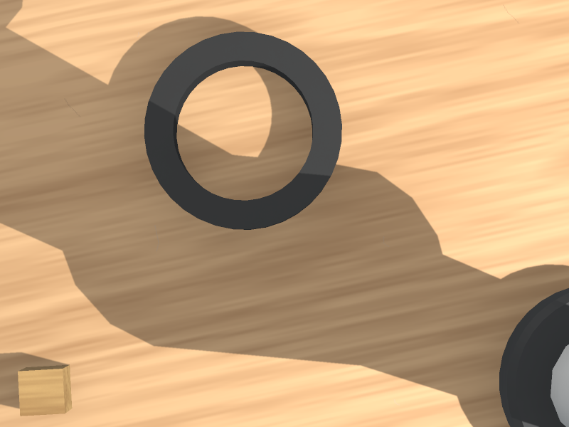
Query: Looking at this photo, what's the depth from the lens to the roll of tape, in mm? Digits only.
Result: 751
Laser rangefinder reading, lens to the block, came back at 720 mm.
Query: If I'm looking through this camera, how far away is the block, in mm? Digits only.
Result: 720
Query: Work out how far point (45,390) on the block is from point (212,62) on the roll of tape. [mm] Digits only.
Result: 192
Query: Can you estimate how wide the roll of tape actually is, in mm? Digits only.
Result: 103
